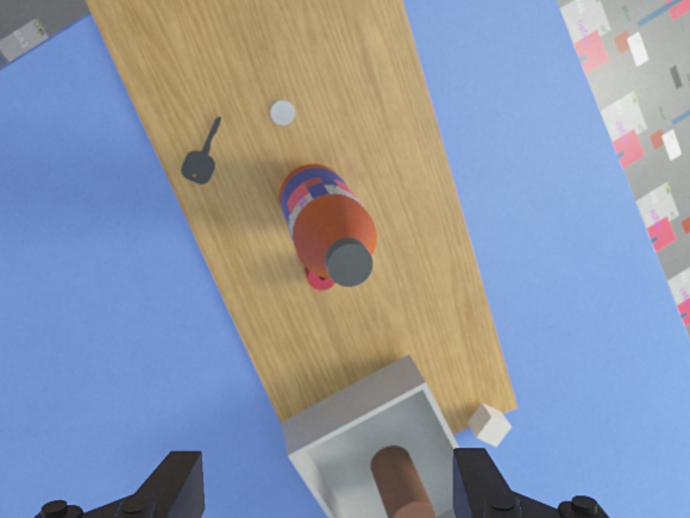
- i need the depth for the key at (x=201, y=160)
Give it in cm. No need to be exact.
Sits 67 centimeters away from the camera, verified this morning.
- 67 centimeters.
